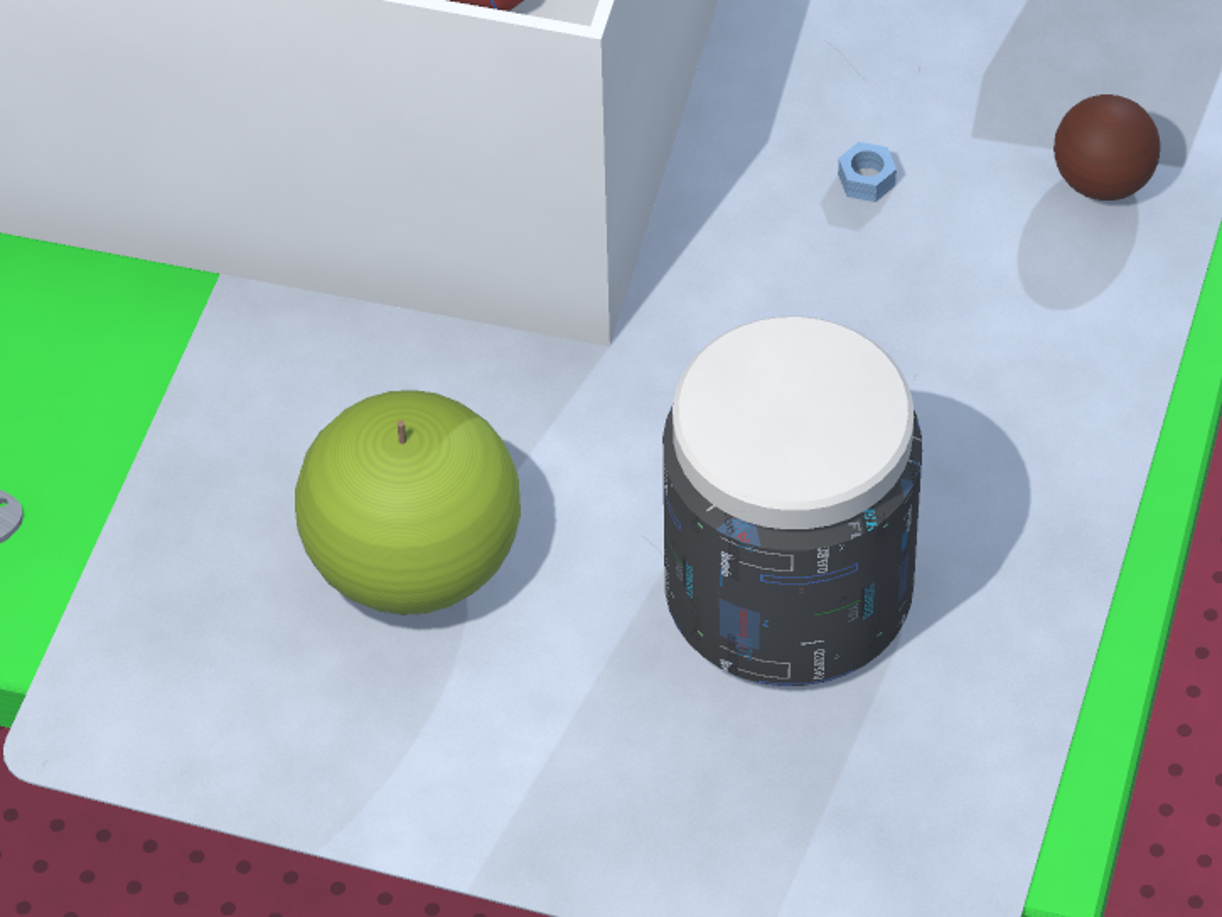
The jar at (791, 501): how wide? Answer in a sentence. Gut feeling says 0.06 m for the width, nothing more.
Measured across, the jar at (791, 501) comes to 0.08 m.
